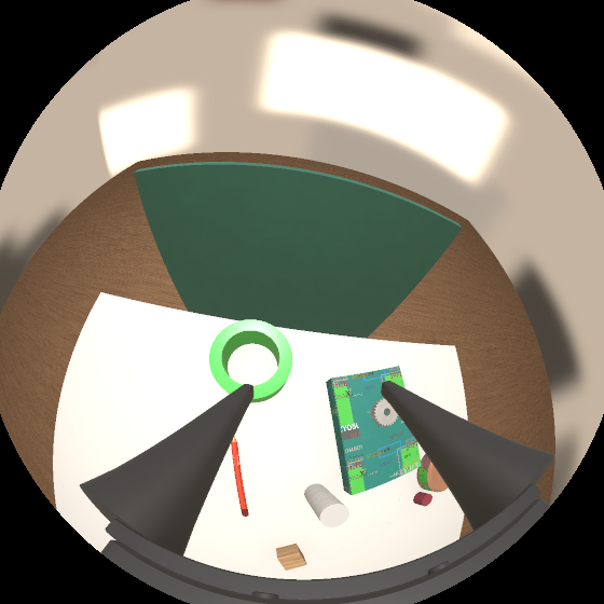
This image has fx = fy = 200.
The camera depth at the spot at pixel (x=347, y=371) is 30.3 centimeters.
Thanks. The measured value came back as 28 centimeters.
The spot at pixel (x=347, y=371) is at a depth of 28 centimeters.
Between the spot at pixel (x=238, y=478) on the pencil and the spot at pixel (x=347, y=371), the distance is 21.3 centimeters.
